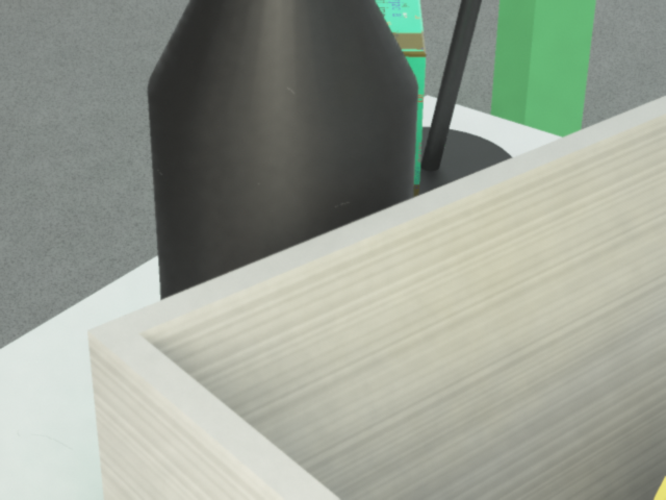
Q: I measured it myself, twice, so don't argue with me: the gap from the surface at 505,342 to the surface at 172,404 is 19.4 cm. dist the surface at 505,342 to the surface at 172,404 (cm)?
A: 19.4
